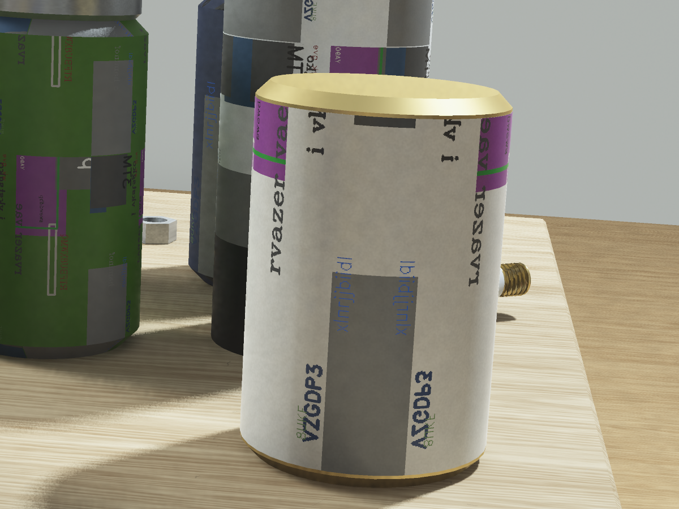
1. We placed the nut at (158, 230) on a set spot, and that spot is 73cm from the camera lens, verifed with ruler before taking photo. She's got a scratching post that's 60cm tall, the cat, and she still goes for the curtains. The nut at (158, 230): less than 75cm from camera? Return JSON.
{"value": true}
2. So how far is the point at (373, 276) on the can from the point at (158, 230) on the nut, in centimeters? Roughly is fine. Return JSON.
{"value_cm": 33}
